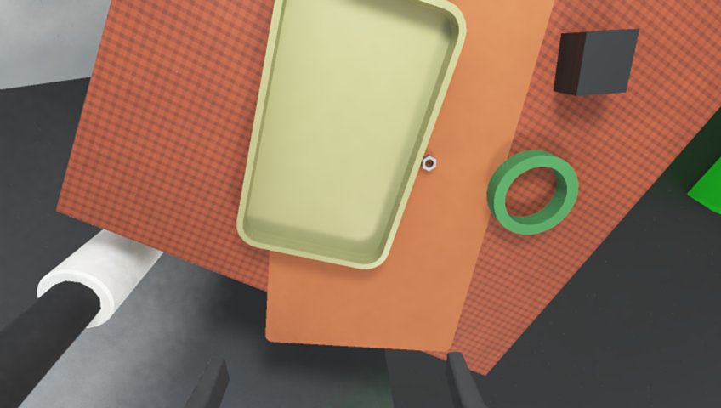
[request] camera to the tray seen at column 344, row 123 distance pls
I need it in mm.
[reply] 419 millimeters
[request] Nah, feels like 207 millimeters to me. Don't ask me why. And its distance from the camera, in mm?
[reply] 419 millimeters
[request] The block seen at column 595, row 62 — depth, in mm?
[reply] 370 millimeters
